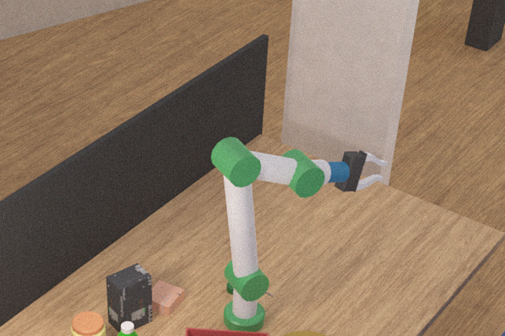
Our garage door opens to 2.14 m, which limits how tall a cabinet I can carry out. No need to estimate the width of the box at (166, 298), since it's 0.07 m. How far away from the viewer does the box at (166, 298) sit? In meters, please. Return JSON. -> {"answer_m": 2.48}
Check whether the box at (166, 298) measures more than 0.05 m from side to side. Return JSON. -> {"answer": true}
